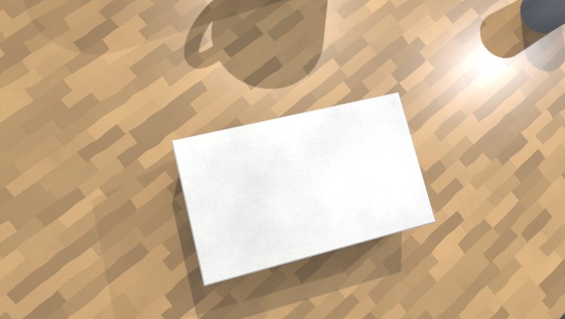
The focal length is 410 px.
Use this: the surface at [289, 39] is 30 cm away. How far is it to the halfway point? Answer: 15 cm
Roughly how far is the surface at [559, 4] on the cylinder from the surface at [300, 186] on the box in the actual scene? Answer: 23.8 cm
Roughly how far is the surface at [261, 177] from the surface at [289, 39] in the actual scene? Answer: 12.2 cm
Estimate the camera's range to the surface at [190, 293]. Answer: 26.5 cm
